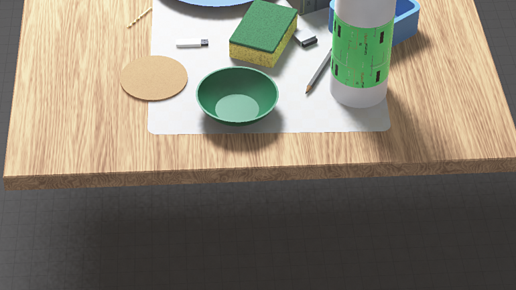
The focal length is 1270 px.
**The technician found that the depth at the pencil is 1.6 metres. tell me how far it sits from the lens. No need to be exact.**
1.6 metres

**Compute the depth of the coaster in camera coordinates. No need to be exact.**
1.6 metres

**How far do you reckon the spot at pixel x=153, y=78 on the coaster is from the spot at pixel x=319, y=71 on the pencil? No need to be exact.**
0.2 metres

